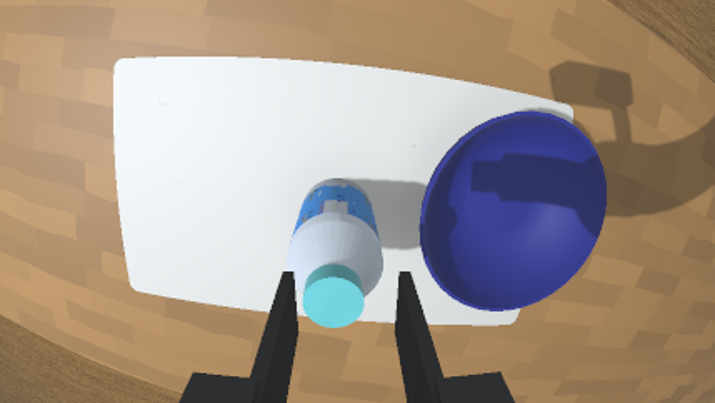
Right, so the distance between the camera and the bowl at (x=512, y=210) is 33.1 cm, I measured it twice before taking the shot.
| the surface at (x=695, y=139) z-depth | 32 cm. |
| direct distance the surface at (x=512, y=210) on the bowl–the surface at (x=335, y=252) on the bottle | 20.1 cm. |
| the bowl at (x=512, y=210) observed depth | 33.1 cm. |
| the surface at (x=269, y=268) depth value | 34.6 cm. |
